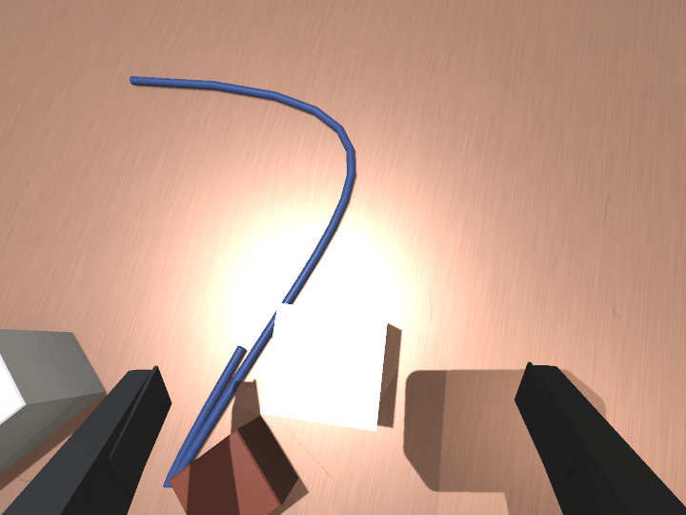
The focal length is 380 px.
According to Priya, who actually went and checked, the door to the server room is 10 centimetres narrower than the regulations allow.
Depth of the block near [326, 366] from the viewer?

Roughly 13.5 centimetres

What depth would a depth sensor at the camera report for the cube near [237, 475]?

Roughly 13.3 centimetres

